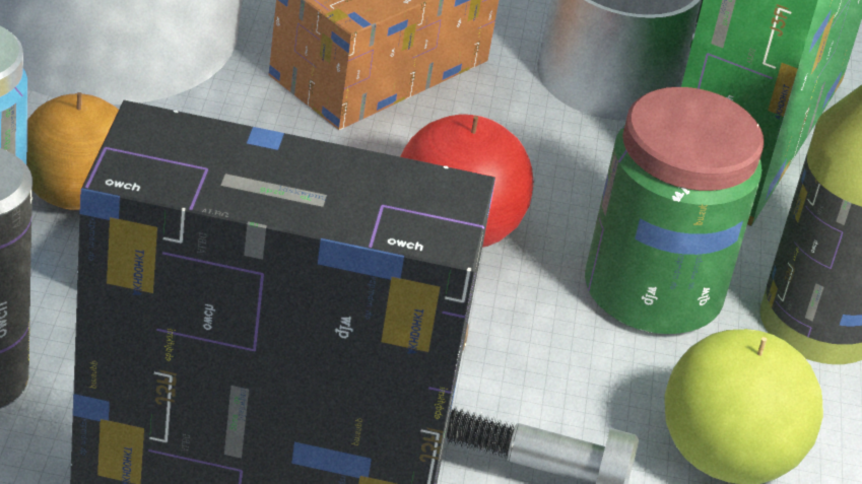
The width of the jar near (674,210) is 3 in.
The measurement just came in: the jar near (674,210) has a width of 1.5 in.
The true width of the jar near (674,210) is 1.5 in.
